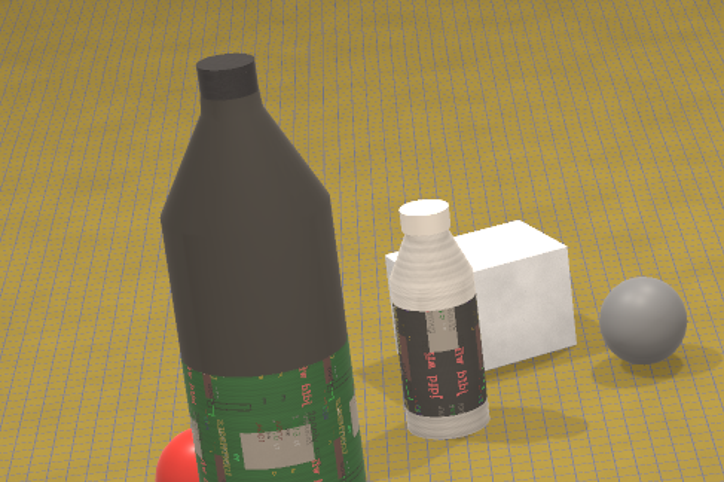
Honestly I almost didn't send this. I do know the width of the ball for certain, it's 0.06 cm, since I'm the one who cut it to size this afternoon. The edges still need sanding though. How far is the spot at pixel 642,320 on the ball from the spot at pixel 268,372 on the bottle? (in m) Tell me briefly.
About 0.4 m.
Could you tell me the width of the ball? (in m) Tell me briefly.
I think there's been a mix-up: it looks like 0.06 m, not 0.06 cm.
